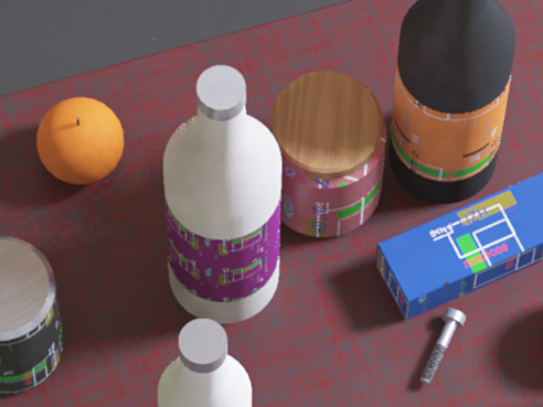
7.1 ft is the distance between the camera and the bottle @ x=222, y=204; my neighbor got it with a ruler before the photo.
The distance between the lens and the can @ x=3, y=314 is 7.3 ft.
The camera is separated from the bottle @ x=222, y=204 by 7.1 ft.
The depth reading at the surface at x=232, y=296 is 7.5 ft.
